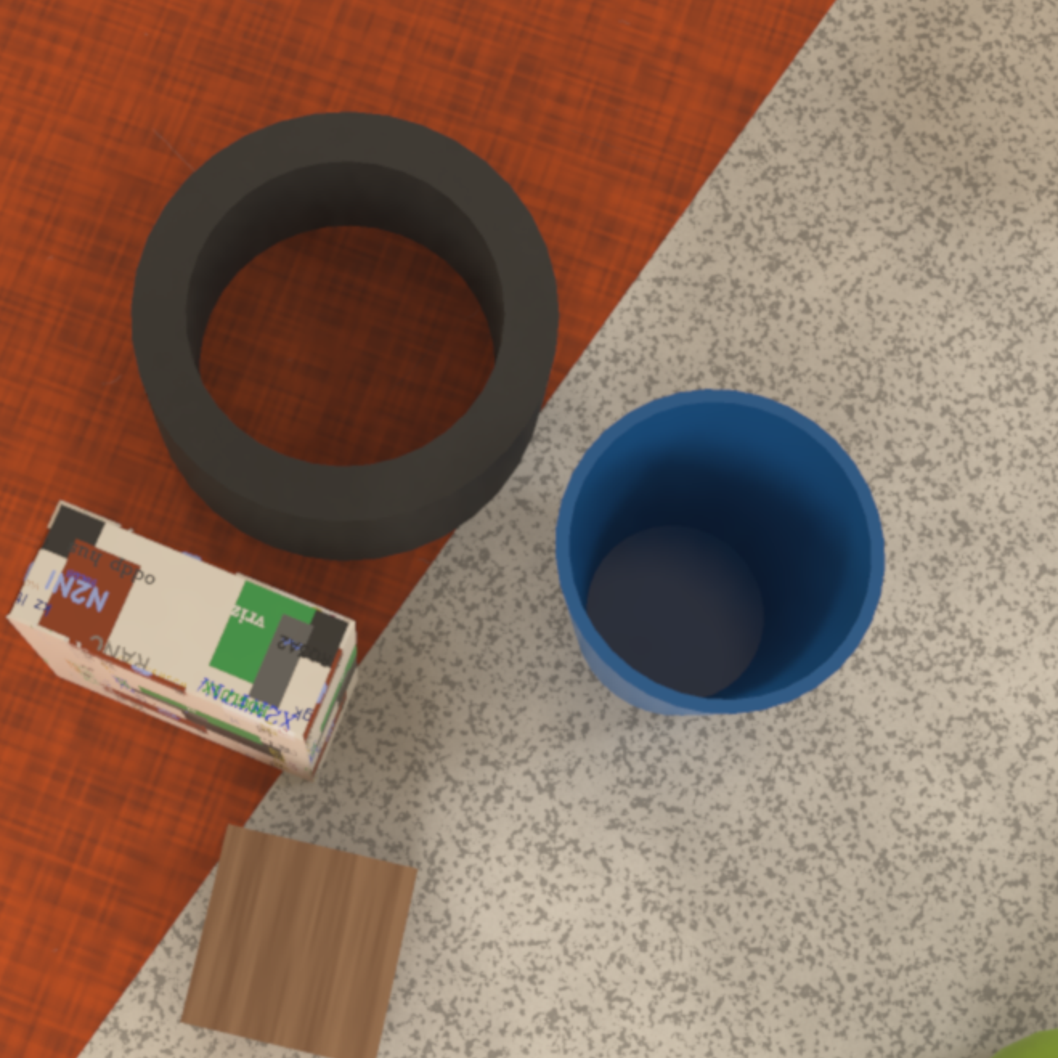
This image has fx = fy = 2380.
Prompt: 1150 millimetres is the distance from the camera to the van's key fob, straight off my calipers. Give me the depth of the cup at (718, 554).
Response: 595 millimetres.

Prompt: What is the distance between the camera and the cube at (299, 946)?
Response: 528 millimetres.

